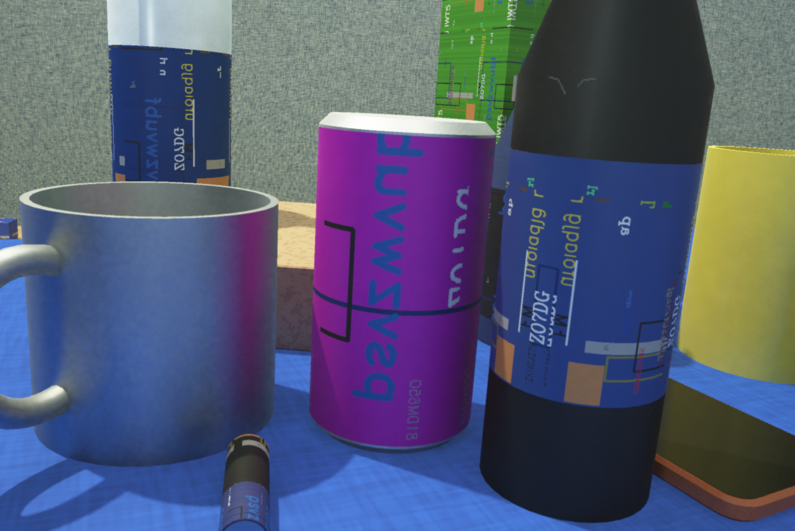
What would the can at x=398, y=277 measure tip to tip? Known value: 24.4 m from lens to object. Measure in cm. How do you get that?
24.4 m can't be right, so I'll go by the picture.
Depth ≈ 24.4 cm
Endpoints: (387, 452), (408, 115)
Apparent size = √((408 − 387)² + (452 − 115)²) = 338 px
Focal length ≈ 700 px
Real size = depth × apparent size ÷ focal length = 24.4 × 338 ÷ 700 = 11.8 cm
